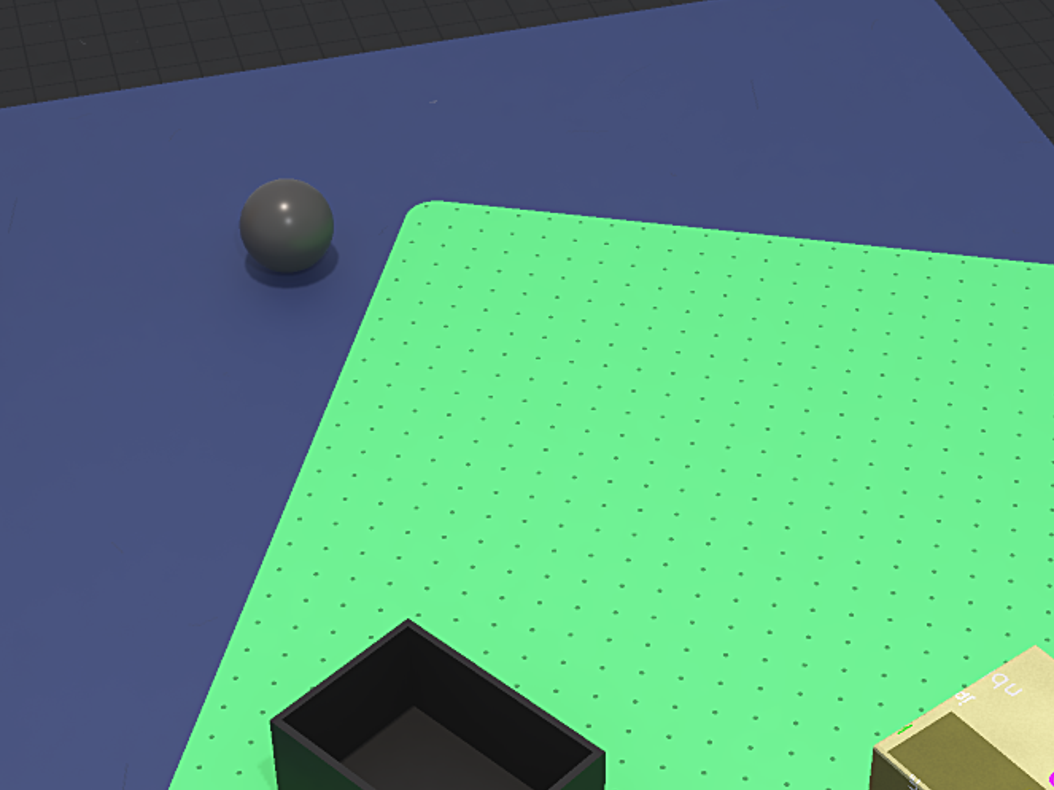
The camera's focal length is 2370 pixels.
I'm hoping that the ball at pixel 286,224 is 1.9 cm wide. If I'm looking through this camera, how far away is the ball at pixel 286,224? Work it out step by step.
Physical span ≈ 4.1 cm
Edges: (240, 224), (333, 224)
Span in the image = 333 - 240 = 93 px
Distance from the camera = focal length * physical span / span in the image = 2370 * 4.1 / 93 = 104.5 cm
